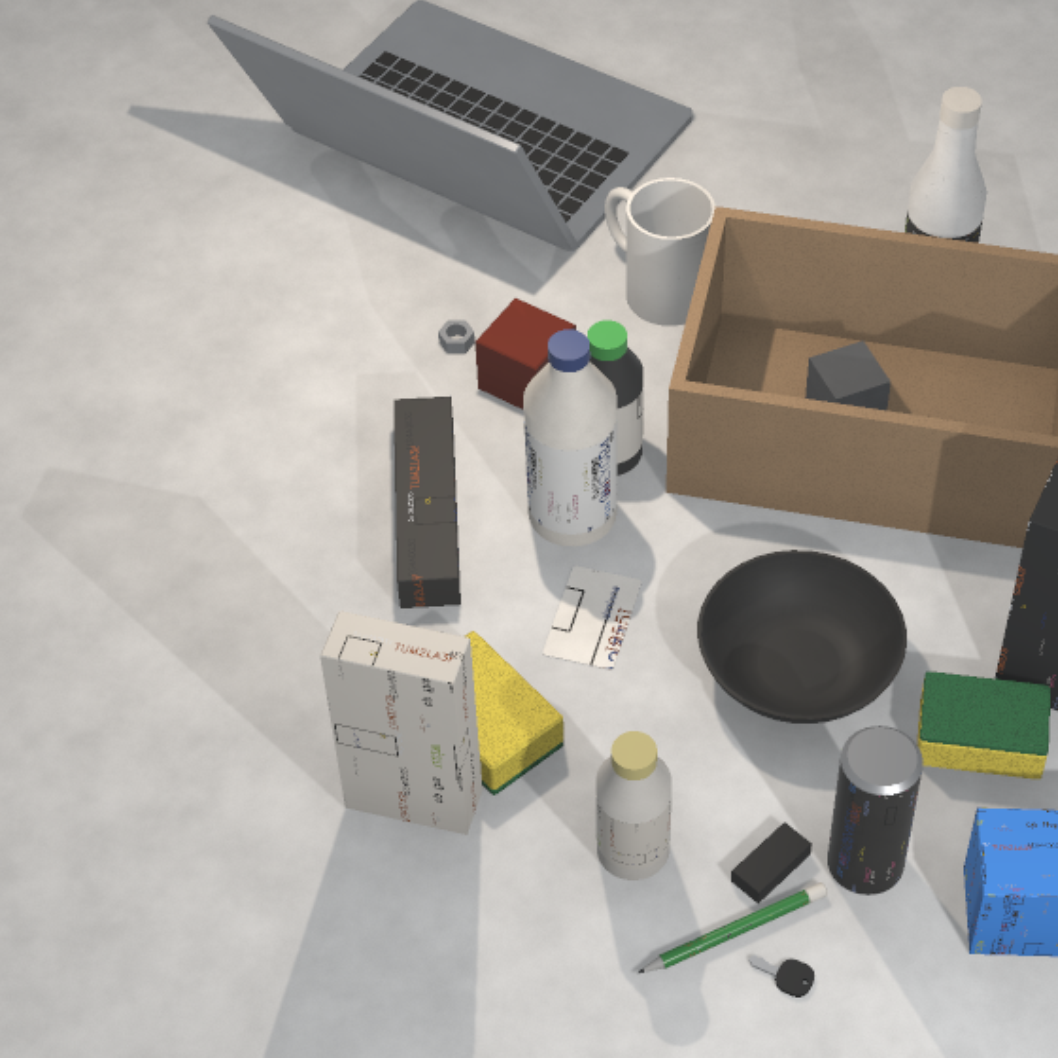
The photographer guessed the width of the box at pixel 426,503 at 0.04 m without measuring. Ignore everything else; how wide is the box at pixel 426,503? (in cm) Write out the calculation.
Depth ≈ 176.5 cm
Edge pixels: (396, 503), (456, 501)
Size in the image = sqrt((456 - 396)^2 + (503 - 501)^2) = 60 px
Focal length ≈ 2330 px
Real size = depth * size in the image / focal length = 176.5 * 60 / 2330 = 4.5 cm
